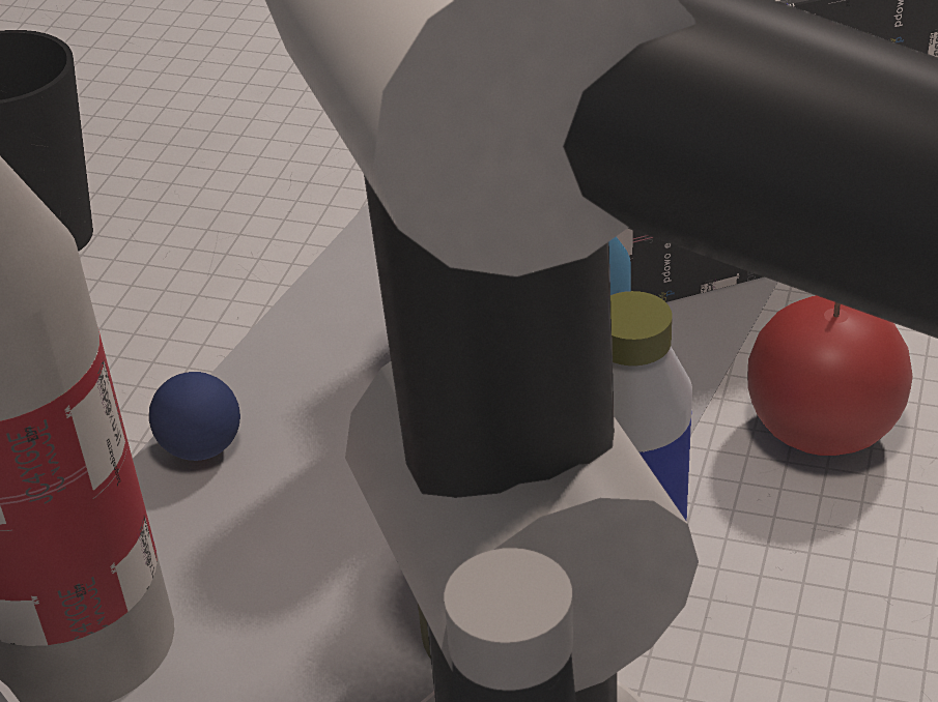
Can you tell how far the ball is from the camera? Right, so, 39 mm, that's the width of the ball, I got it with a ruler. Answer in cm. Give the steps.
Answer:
True size ≈ 3.9 cm (given)
Opposite edges: (149, 416), (239, 416)
Size in the image = 239 − 149 = 90 px
Focal length ≈ 1700 px
Distance = focal length × true size ÷ size in the image = 1700 × 3.9 ÷ 90 = 73.7 cm
